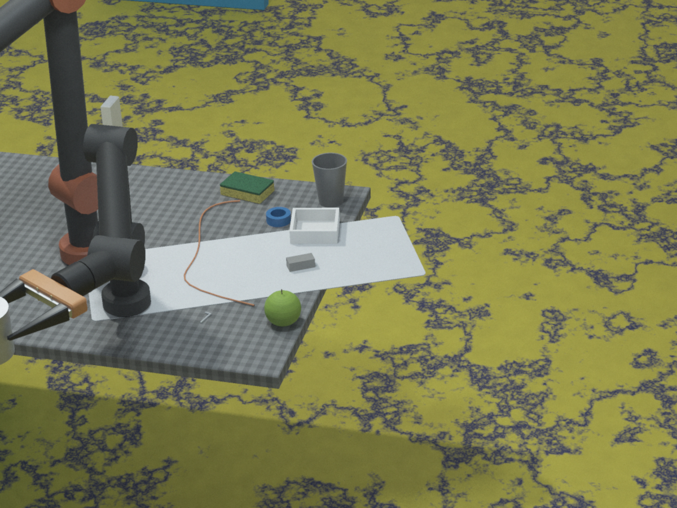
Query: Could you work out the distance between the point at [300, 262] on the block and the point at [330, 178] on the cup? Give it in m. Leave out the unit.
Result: 0.25
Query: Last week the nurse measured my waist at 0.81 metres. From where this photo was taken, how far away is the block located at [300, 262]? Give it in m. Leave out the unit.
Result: 3.05
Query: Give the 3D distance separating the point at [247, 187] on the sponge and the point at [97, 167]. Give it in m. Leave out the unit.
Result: 0.59
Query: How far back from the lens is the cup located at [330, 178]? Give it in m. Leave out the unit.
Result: 3.22
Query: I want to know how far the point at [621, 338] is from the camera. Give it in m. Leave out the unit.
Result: 3.94
